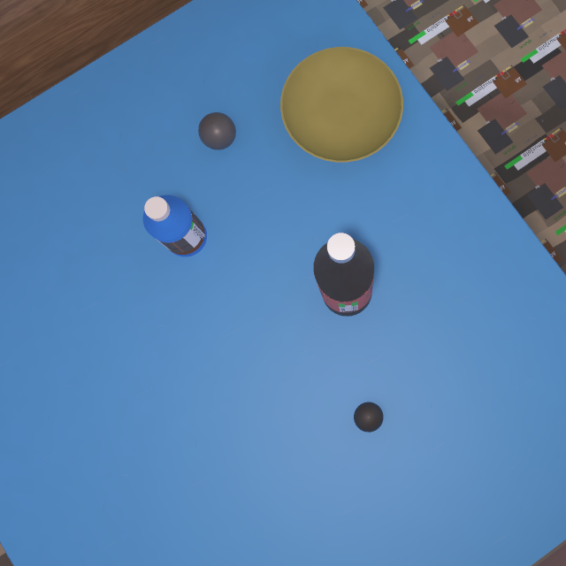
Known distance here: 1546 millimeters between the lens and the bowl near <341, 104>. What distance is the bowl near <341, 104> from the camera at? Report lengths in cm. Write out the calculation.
Depth ≈ 154.6 cm (as stated)
No estimate is needed, so the answer is 154.6 cm.
